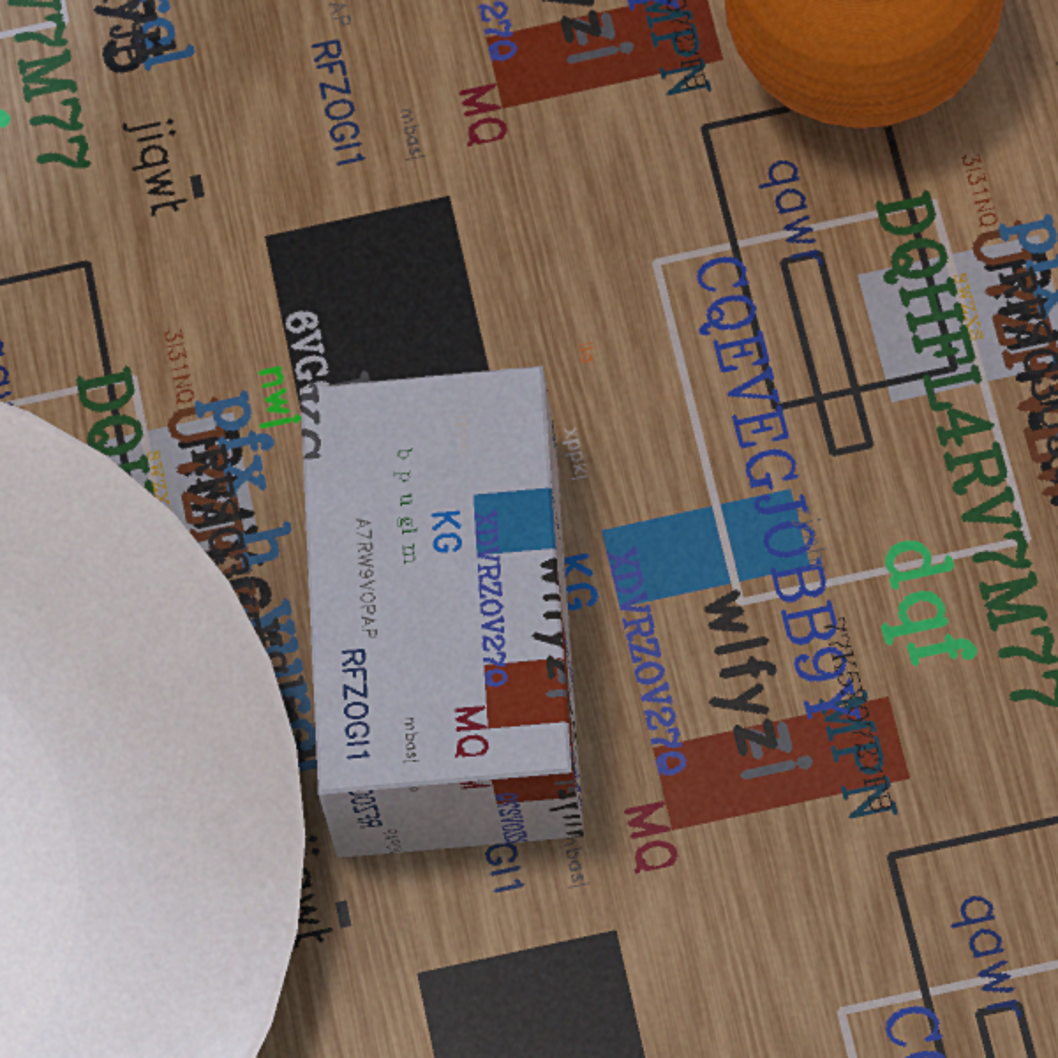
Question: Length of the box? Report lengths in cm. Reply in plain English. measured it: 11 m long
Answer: About 10.8 centimetres, going by the photo. Is 11 m a typo?

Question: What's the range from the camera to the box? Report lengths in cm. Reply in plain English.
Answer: 114.9 centimetres, roughly.

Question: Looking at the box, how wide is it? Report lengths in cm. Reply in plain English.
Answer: 5.7 centimetres wide.

